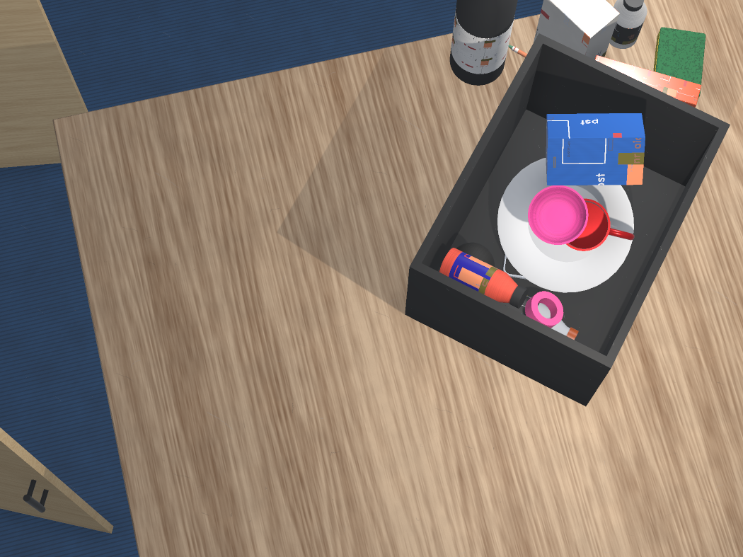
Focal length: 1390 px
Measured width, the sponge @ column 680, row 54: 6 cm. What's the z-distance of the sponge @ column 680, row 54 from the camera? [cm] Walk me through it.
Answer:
Real size = 6.0 cm, as given
Endpoints: (655, 51), (703, 59)
Apparent size = √((703 − 655)² + (59 − 51)²) = 49 px
Depth = focal length × real size / apparent size = 1390 × 6.0 / 49 = 170.2 cm
